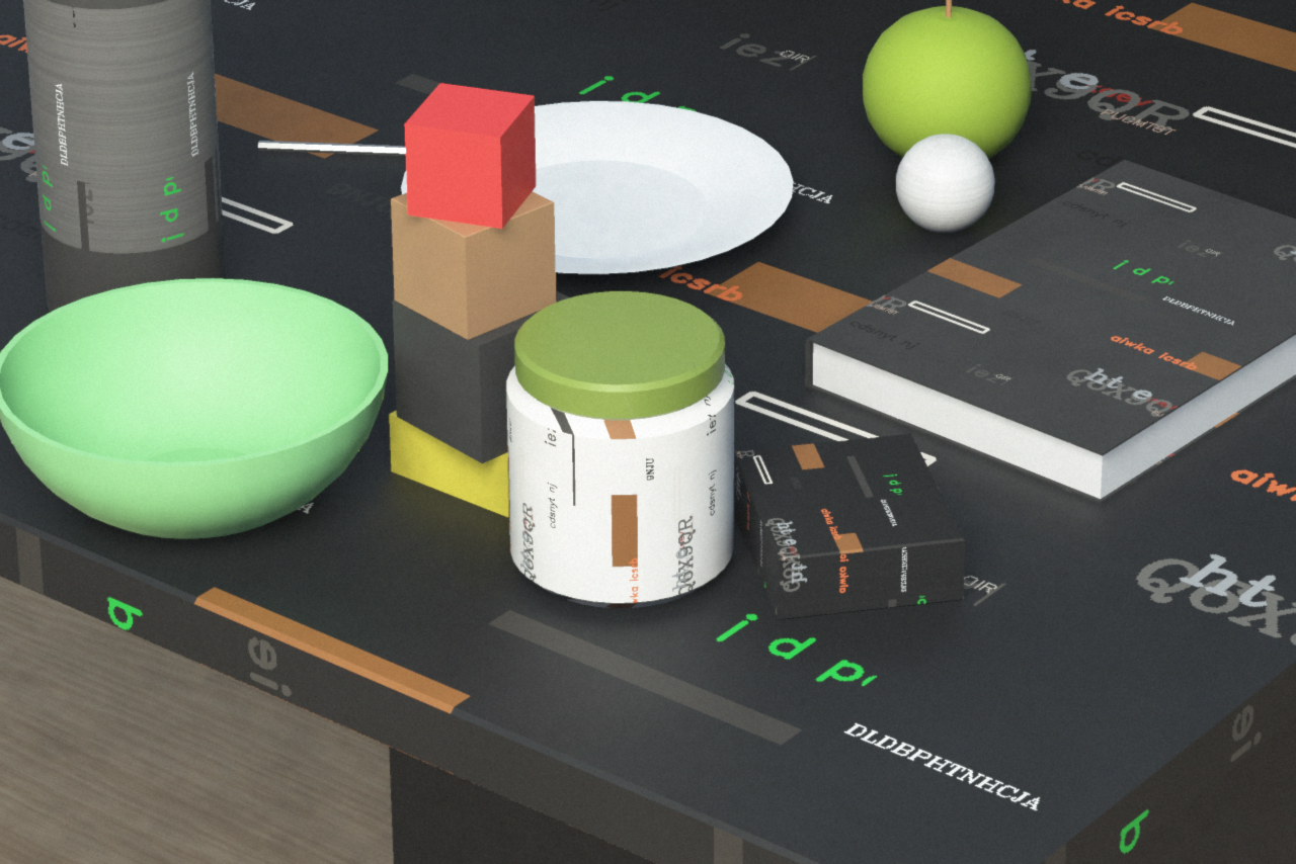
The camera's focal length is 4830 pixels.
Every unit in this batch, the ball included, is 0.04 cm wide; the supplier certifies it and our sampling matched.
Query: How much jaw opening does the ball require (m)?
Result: I think there's been a mix-up: it looks like 0.04 m, not 0.04 cm.
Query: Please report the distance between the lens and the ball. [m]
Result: 2.07 m
